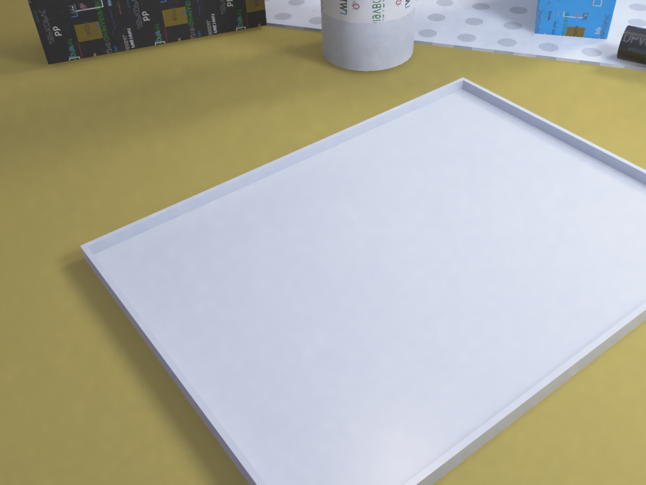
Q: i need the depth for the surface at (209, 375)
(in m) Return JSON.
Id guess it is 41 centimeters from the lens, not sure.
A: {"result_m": 0.333}
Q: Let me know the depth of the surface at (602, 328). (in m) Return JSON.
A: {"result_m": 0.345}
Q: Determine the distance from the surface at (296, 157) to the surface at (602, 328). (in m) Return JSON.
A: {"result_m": 0.218}
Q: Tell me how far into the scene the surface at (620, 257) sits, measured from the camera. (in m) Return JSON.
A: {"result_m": 0.383}
